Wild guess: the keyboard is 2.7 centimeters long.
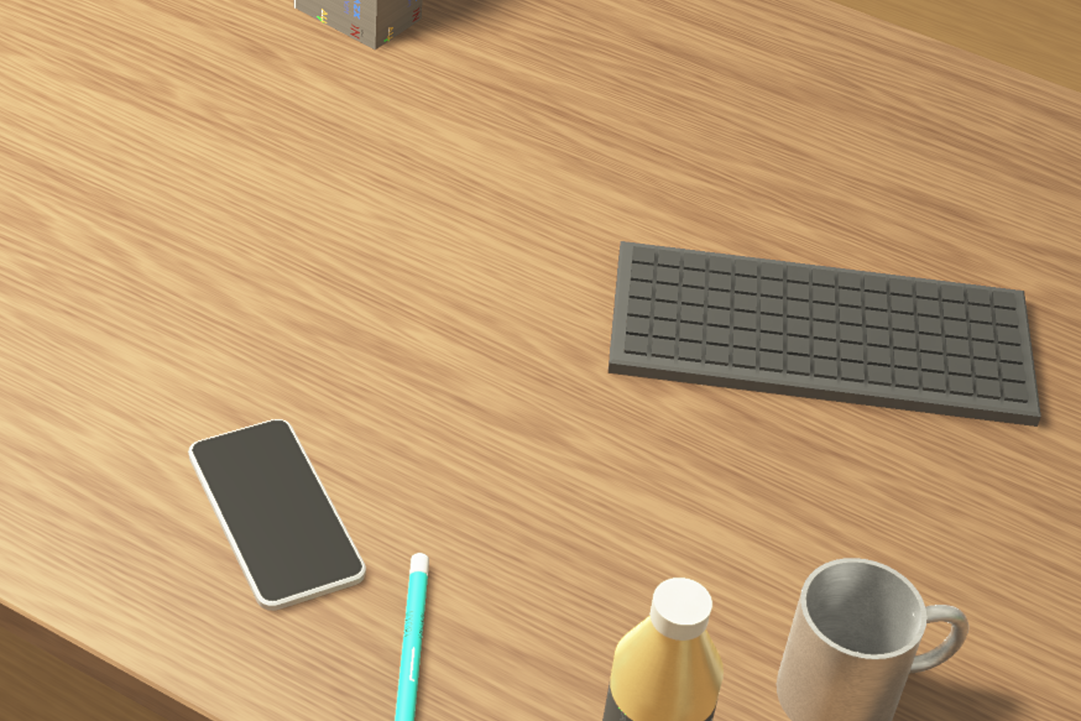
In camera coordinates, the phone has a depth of 123.1 centimeters.
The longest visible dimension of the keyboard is 30.1 centimeters.
